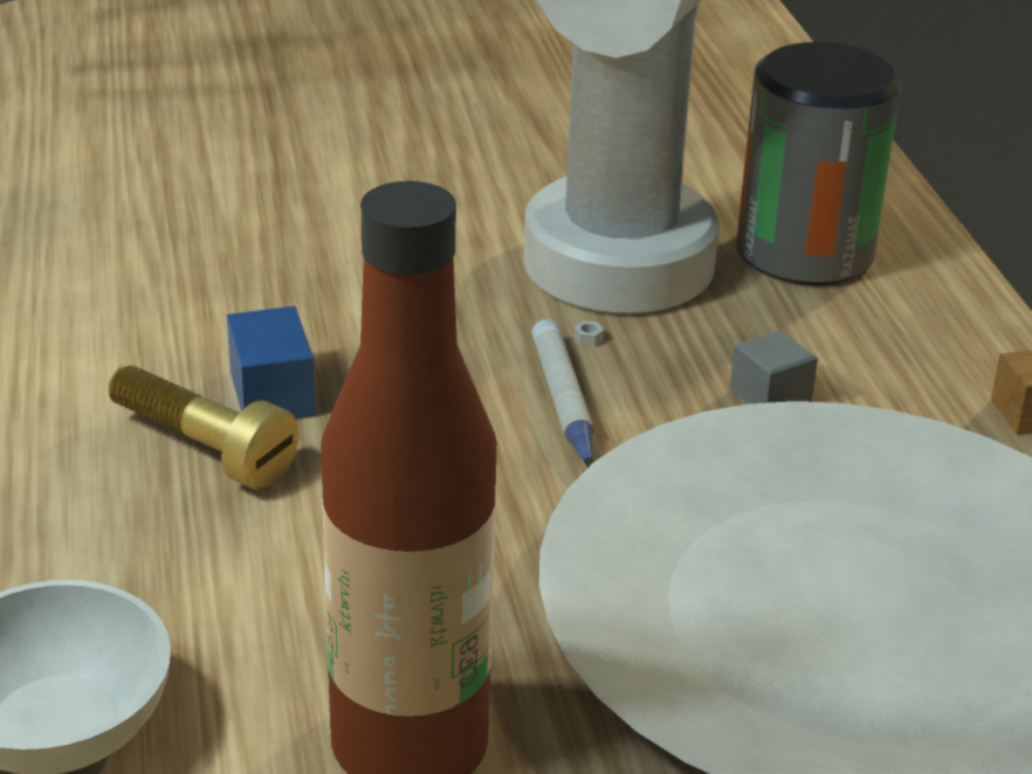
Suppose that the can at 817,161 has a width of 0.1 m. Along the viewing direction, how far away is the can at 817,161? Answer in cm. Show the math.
Physical span = 10.0 cm (as stated)
Endpoints: (746, 155), (887, 171)
Span in the image = √((887 - 746)² + (171 - 155)²) = 142 px
Focal length ≈ 1880 px
Distance from the camera = focal length · physical span / span in the image = 1880 · 10.0 / 142 = 132.4 cm
